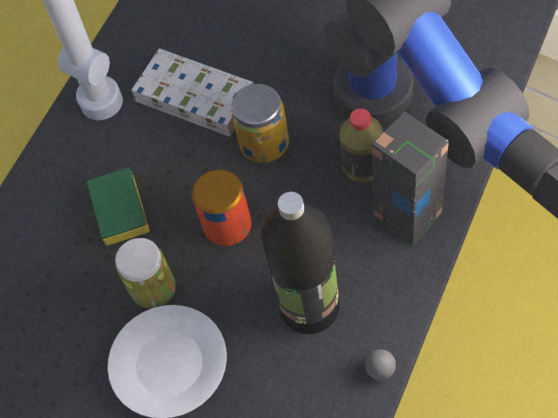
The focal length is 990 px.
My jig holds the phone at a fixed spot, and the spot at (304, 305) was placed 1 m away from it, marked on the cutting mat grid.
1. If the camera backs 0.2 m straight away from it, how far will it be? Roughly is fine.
1.2 m.
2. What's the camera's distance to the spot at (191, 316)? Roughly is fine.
1.1 m.
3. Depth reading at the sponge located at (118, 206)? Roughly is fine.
1.1 m.
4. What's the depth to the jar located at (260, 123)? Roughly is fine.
1.1 m.
